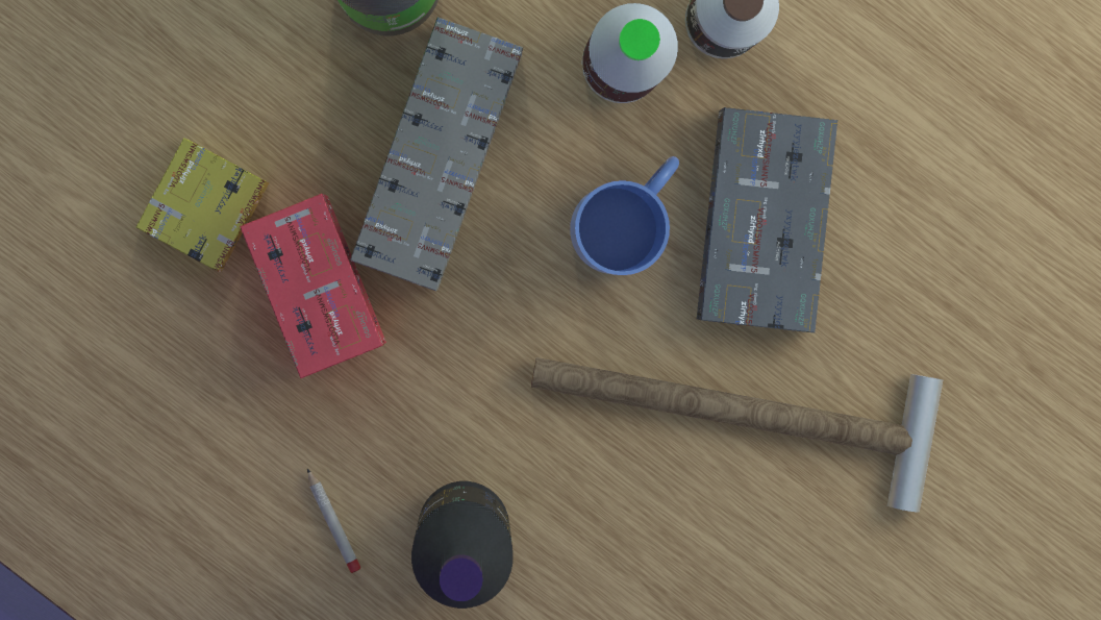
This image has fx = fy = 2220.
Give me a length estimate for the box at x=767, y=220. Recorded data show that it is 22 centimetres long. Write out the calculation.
Real size = 22.0 cm (your figure)
Answer: 22.0 cm
